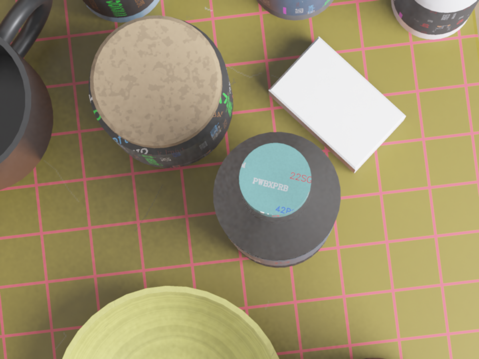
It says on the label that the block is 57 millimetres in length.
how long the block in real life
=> 57 millimetres
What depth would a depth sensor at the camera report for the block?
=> 809 millimetres
